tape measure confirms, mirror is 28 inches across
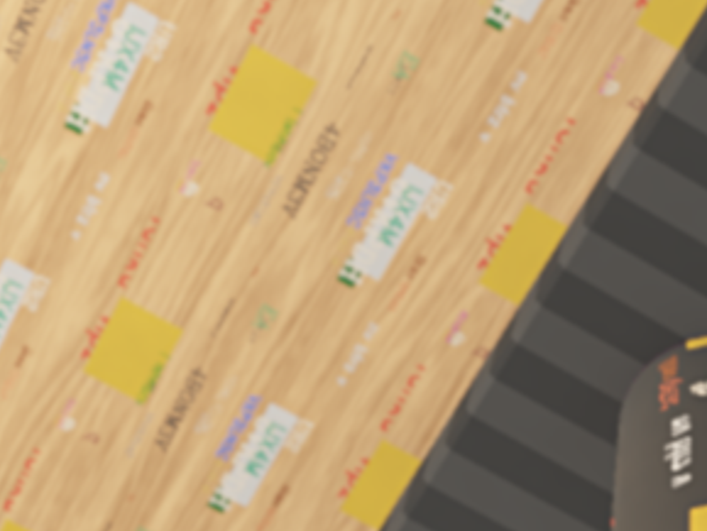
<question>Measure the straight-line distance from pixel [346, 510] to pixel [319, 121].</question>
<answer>That's roughly 13.9 inches.</answer>
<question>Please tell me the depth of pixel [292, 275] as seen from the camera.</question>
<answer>It's roughly 54.9 inches from the lens.</answer>
